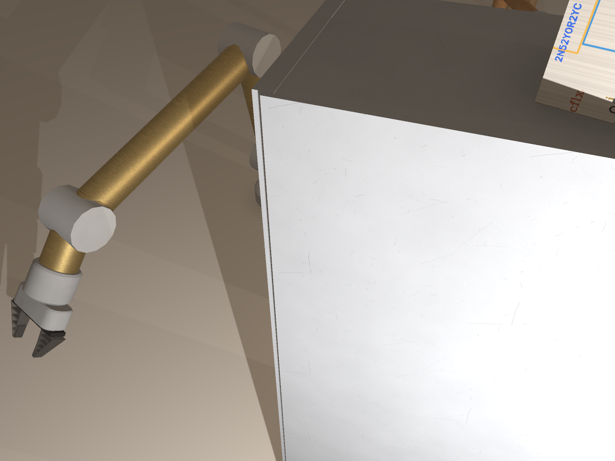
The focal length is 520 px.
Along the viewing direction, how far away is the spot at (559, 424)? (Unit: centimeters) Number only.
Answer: 36.7
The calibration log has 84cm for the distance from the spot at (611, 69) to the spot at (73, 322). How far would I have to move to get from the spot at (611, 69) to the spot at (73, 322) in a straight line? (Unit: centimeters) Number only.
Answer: 84
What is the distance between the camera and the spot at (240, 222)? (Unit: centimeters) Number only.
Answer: 102.5
